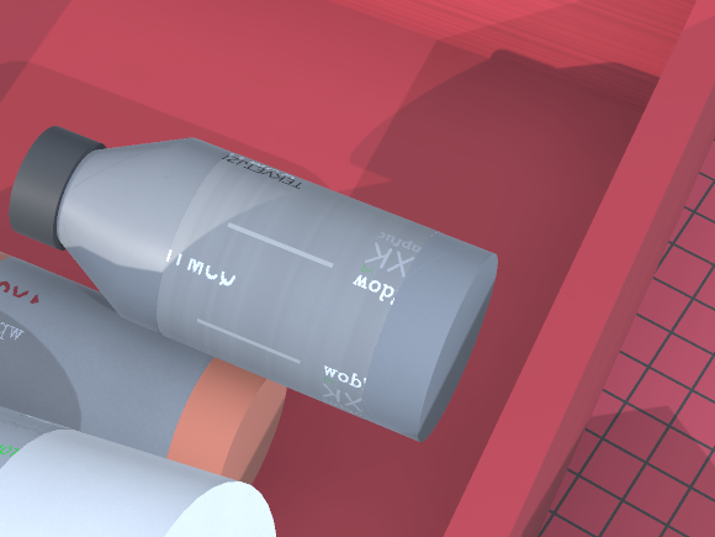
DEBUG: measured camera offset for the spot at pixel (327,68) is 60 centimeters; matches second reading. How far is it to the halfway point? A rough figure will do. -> That would be 30 centimeters.
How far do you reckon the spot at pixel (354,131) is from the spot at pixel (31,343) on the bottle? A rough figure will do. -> 14 centimeters
